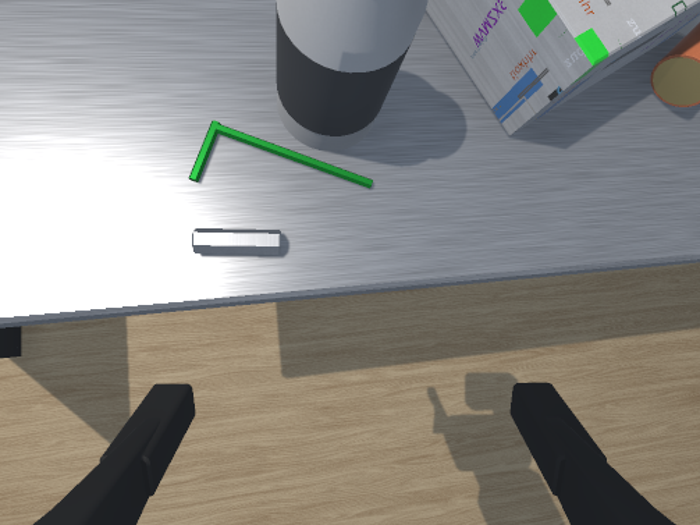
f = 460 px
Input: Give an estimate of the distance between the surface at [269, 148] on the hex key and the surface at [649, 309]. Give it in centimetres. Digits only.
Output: 99.9
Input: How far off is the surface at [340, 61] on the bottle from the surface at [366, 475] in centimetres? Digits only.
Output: 80
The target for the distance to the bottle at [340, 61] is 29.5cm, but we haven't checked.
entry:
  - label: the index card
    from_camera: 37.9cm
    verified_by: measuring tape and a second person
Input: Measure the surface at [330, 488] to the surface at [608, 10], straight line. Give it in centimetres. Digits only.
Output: 80.2
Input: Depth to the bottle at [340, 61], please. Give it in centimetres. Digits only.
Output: 12.7
